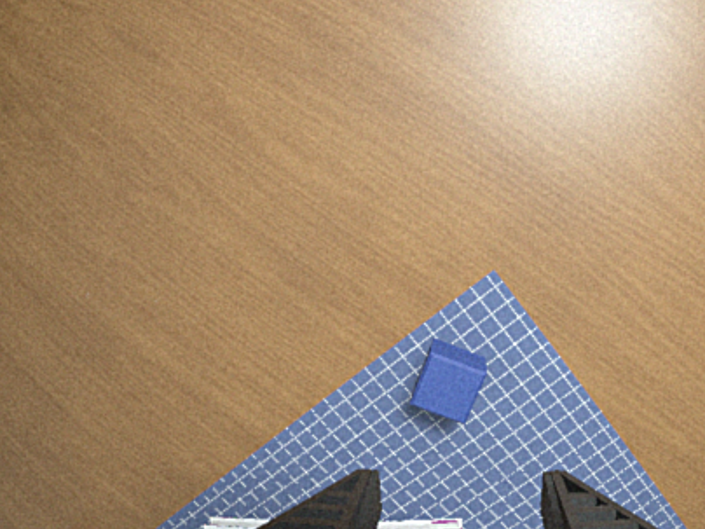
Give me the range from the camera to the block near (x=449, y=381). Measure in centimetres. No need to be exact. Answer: 23
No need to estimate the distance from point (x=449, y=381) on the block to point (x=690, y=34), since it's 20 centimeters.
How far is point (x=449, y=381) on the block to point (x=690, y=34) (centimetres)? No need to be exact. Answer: 20
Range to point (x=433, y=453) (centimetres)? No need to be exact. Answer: 26
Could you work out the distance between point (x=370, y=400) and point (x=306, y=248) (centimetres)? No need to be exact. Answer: 8
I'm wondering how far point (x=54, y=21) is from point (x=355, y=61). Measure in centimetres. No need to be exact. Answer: 19
